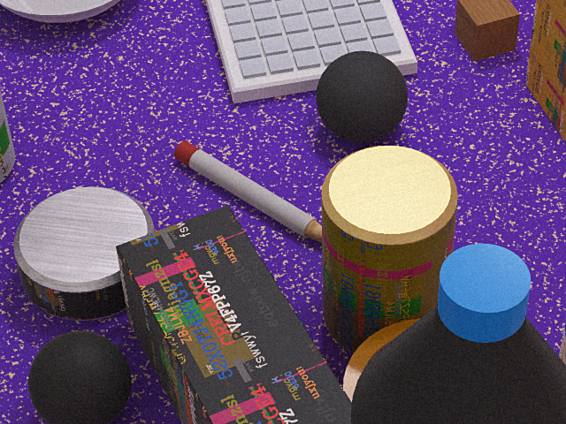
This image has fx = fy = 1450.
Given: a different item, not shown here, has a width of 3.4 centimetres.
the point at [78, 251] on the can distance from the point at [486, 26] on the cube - 33 centimetres.
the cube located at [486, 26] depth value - 100 centimetres.
